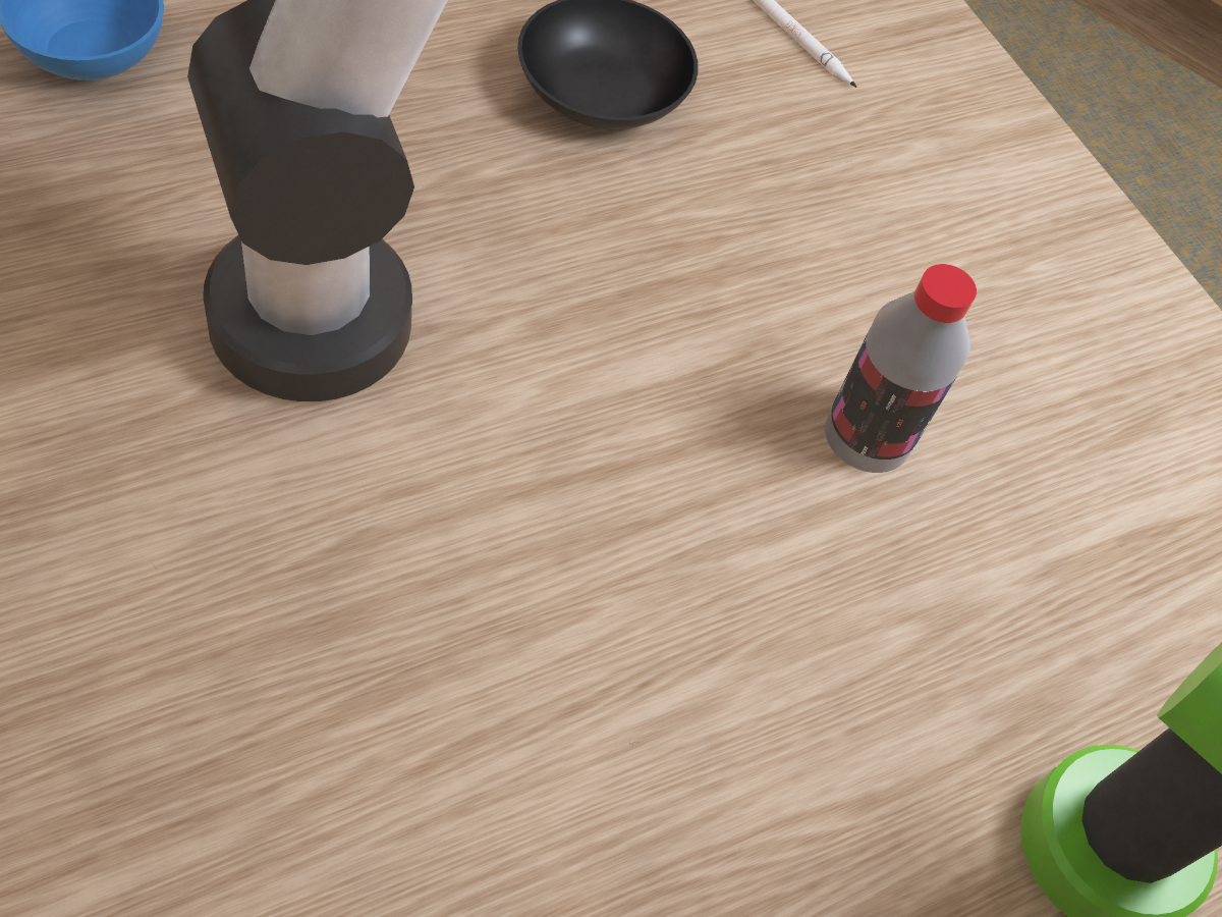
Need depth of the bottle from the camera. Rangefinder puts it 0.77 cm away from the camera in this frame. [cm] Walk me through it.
0.77 cm can't be right, so I'll go by the picture.
Actual size ≈ 5.4 cm
Endpoints: (861, 345), (949, 389)
Size in pixels = √((949 - 861)² + (389 - 345)²) = 98 px
Focal length ≈ 1370 px
Distance = focal length · actual size / size in pixels = 1370 · 5.4 / 98 = 75.5 cm
